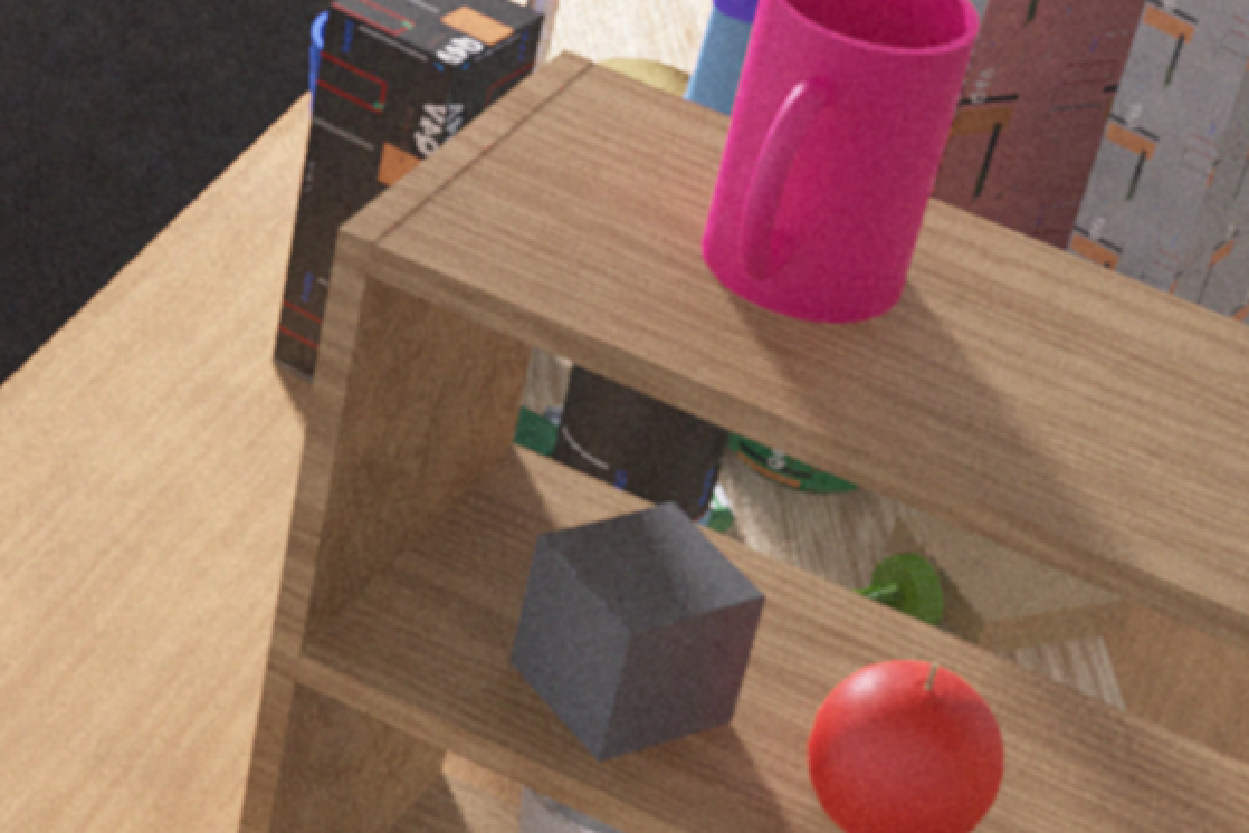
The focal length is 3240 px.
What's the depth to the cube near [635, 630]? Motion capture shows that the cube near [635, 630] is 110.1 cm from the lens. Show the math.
Depth = 110.1 cm (from the question)
No estimate is needed, so the answer is 110.1 cm.
